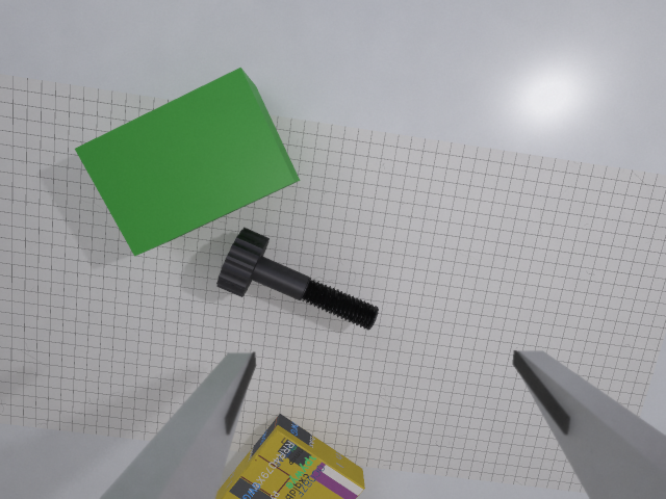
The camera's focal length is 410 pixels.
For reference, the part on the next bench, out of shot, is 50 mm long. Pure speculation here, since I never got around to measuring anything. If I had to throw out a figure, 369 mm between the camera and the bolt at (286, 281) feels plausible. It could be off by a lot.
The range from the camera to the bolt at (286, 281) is 238 mm.
